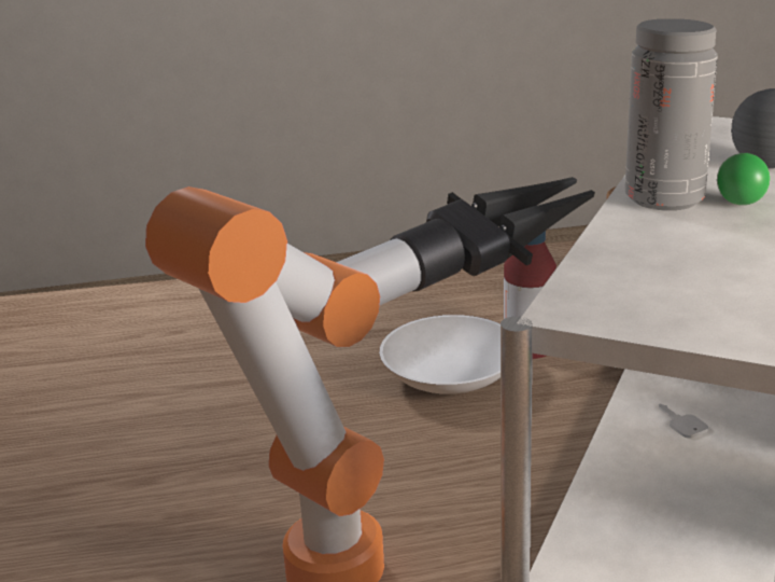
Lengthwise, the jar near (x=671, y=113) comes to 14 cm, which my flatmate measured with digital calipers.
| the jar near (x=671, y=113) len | 14 cm |
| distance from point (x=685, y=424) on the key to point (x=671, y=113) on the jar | 29 cm |
